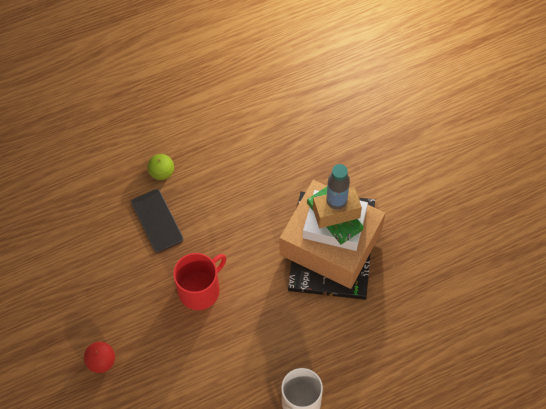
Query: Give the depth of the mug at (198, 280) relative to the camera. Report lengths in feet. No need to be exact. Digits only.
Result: 7
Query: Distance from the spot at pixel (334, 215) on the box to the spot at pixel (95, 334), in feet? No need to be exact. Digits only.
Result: 2
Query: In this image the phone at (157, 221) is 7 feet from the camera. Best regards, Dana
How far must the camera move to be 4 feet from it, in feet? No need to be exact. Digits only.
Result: 3
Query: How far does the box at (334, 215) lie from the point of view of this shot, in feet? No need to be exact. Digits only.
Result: 6
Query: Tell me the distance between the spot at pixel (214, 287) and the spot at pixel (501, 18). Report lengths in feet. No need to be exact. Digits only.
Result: 3
